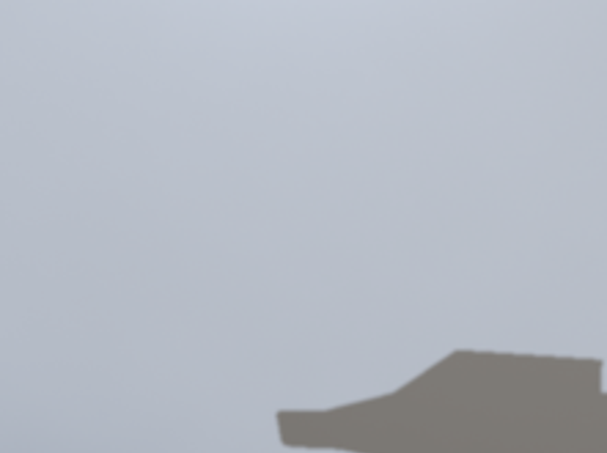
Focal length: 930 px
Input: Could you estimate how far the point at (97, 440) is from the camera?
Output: Maybe 19.3 cm.
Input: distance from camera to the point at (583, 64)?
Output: It's about 13.4 cm away.
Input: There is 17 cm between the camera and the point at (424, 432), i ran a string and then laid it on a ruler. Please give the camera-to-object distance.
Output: The answer is 17 cm.
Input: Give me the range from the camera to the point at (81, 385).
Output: Depth: 18.5 cm.
